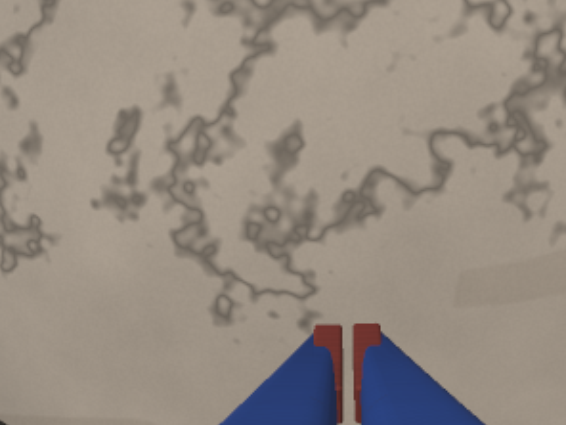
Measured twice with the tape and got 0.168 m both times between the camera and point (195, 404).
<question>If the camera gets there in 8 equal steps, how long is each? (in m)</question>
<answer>0.021 m.</answer>
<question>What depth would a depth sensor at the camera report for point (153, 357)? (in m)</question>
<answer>0.163 m.</answer>
